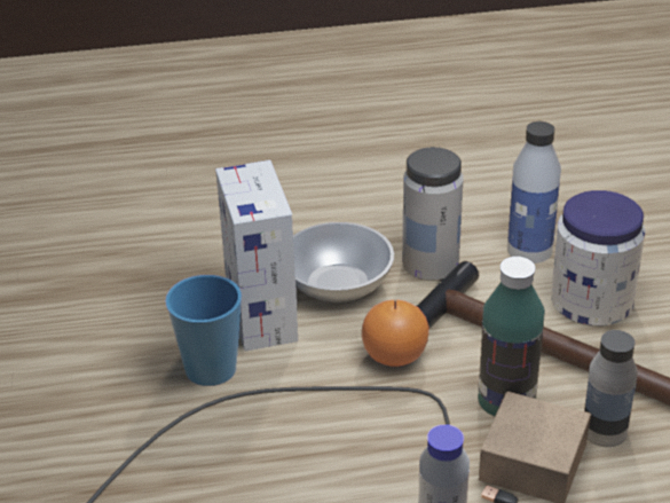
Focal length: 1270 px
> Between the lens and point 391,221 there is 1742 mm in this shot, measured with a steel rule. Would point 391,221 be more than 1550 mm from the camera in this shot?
Yes
